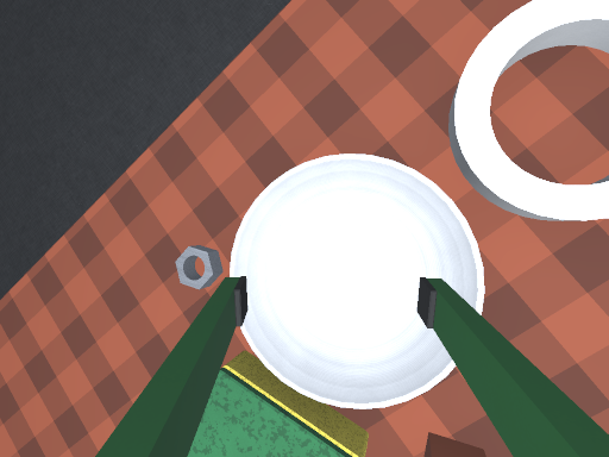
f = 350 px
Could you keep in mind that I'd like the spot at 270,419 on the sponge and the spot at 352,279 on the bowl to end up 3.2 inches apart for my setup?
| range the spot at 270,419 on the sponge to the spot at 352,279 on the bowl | 3.6 inches |
